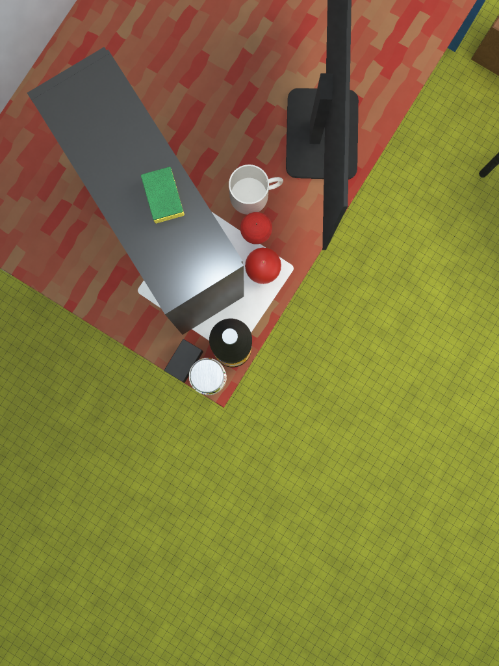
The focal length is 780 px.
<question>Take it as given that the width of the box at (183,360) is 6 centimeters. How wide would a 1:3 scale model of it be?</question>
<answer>2 centimeters</answer>
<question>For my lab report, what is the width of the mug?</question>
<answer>about 13 centimeters</answer>
